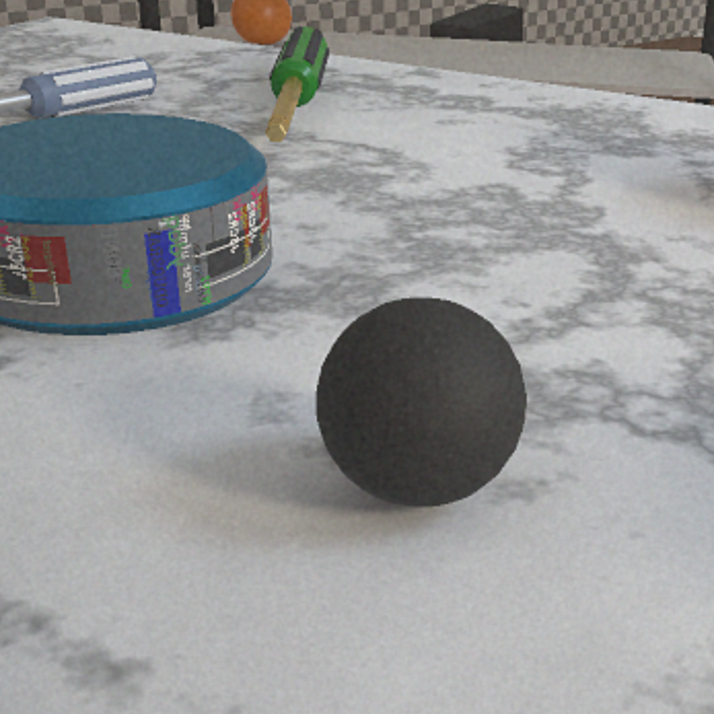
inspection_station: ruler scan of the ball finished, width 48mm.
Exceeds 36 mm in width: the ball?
Yes
